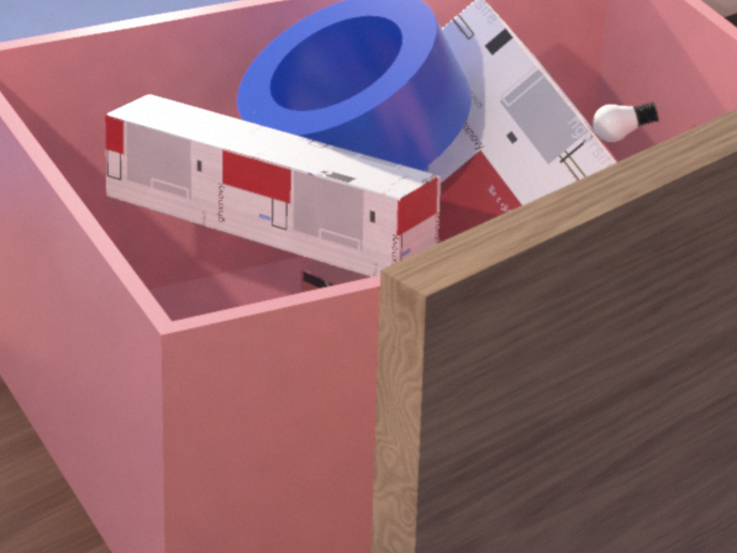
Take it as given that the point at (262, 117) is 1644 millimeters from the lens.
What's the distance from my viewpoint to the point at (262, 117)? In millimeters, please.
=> 1644 millimeters
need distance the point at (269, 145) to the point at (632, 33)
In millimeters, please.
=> 346 millimeters
